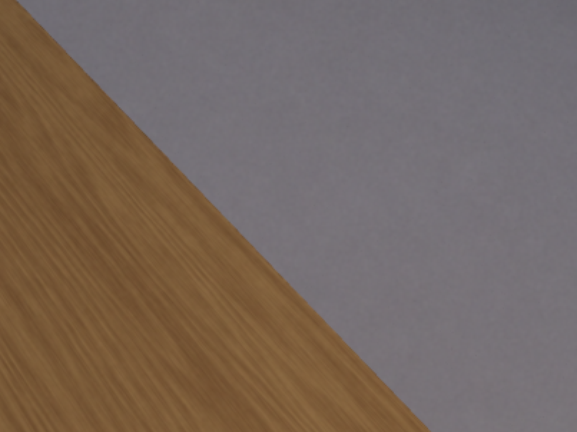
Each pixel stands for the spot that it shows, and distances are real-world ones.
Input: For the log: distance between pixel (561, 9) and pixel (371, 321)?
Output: 1.29 m
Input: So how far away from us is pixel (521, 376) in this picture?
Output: 1.4 m
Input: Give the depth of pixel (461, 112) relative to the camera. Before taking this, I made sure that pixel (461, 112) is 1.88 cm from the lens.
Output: It looks closer to 1.88 m, so I'd double-check that 1.88 cm.
